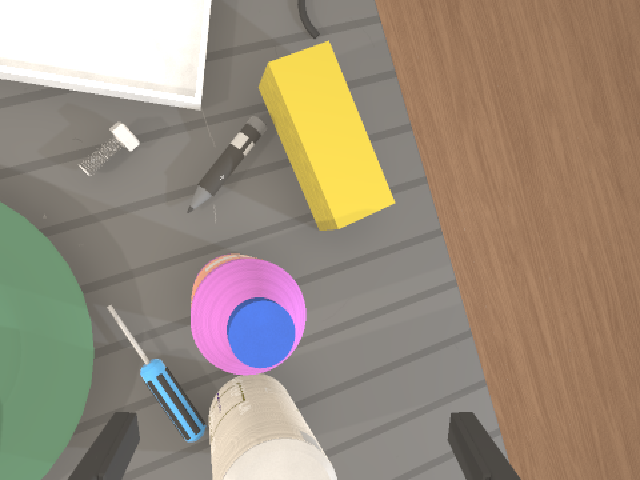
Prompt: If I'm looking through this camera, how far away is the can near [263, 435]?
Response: Around 22.5cm

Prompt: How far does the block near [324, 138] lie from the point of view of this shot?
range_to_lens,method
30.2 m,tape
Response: I think there's been a mix-up: it looks like 30.2cm, not 30.2 m.

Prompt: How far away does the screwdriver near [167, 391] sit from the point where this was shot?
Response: Around 29.7cm

